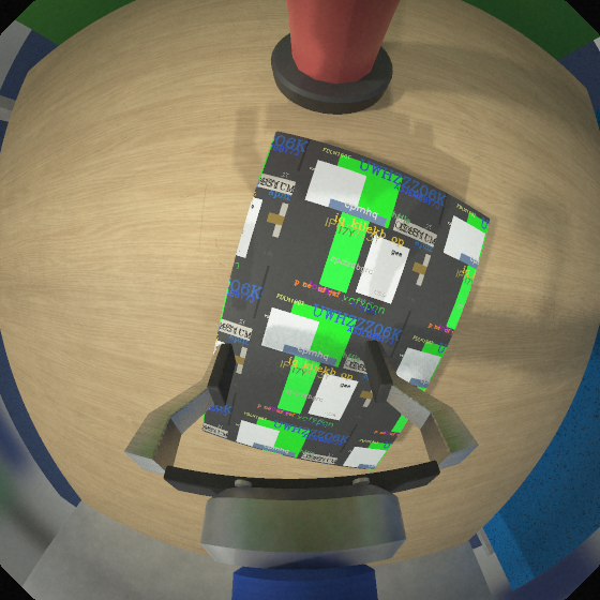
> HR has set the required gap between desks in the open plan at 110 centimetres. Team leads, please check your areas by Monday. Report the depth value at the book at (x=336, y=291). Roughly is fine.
About 14 centimetres.
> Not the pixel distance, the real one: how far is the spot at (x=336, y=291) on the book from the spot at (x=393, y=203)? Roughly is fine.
About 6 centimetres.
